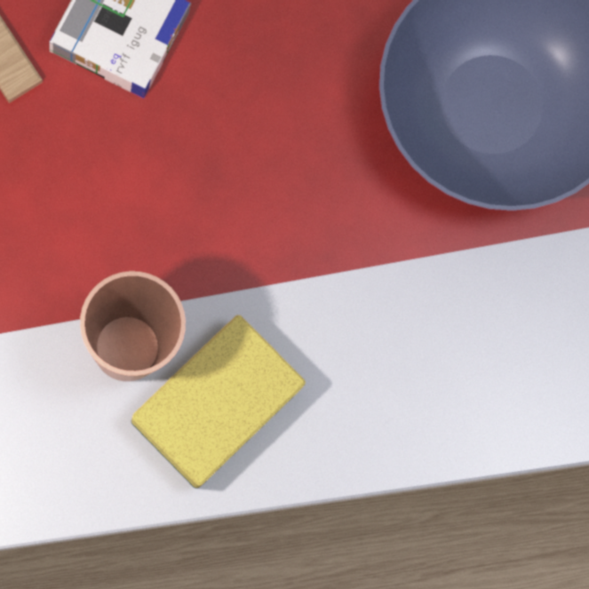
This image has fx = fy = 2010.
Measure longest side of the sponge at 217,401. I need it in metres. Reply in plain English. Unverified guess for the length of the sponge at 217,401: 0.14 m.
Roughly 0.11 m.

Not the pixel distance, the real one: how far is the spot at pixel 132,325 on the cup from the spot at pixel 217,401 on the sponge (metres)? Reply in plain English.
Looks like 0.09 m.

